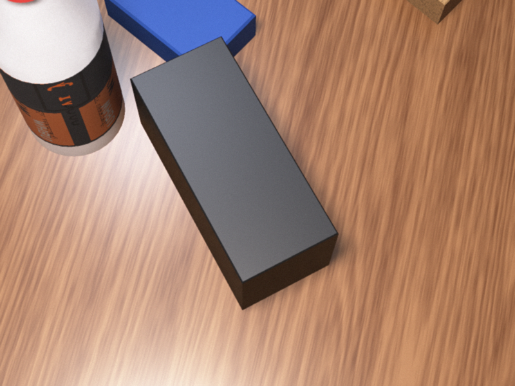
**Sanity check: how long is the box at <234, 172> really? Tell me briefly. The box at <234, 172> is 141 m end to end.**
I think there's been a mix-up: it looks like 141mm, not 141 m.

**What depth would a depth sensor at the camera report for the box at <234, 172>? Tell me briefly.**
505mm.

